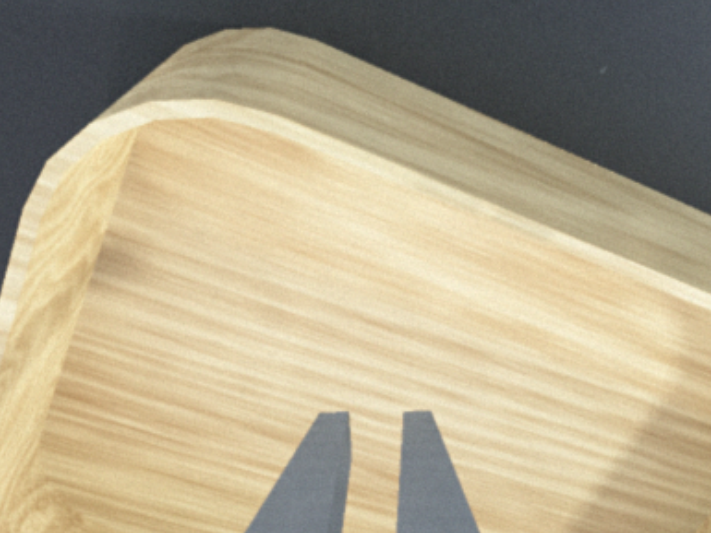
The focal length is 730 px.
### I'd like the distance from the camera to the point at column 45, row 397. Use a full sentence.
Seen from the camera, the point at column 45, row 397 lies at a depth of 19.3 cm.

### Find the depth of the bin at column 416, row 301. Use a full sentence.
Measured from the camera, the bin at column 416, row 301 is 18.3 cm away.

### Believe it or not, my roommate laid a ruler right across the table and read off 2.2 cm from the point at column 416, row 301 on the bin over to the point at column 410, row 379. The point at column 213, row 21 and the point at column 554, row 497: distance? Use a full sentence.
Going straight from the point at column 213, row 21 to the point at column 554, row 497 covers 14.6 cm.

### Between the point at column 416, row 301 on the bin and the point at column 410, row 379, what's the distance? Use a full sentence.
As the crow flies, the point at column 416, row 301 on the bin to the point at column 410, row 379 is 2.2 cm.

